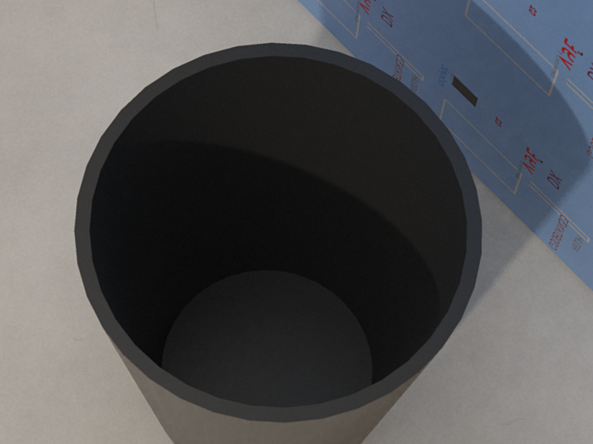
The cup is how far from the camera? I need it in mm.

502 millimetres

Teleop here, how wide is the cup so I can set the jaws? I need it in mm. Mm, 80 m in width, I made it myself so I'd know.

It looks closer to 80 millimetres, so I'd double-check that 80 m.

